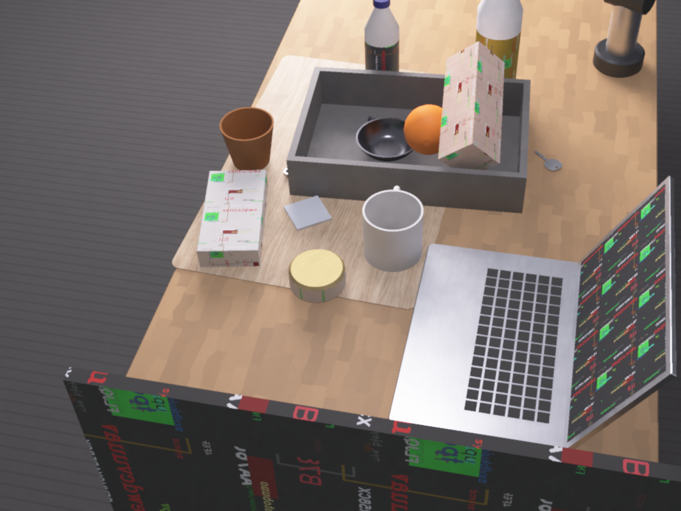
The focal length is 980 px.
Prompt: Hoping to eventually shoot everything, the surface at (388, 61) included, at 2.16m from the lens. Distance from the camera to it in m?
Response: 1.73m

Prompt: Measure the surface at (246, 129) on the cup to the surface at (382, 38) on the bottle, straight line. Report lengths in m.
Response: 0.28m

